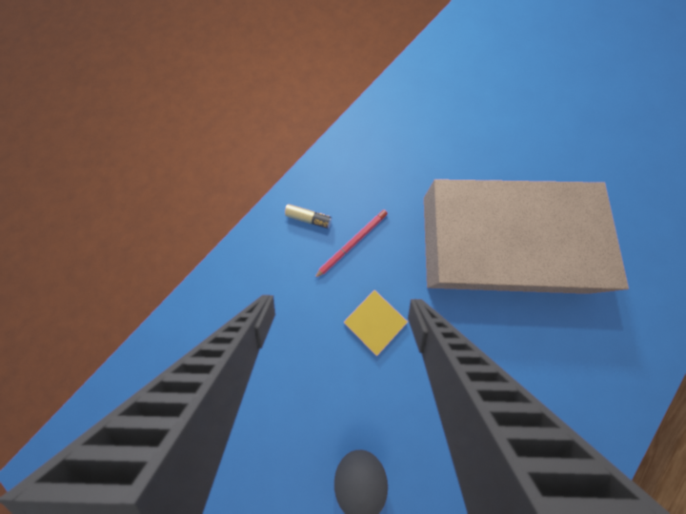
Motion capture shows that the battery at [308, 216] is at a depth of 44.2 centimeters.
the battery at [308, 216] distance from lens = 44.2 centimeters
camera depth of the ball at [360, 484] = 30.8 centimeters
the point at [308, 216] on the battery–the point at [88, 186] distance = 205.2 centimeters
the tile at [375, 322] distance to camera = 40.7 centimeters
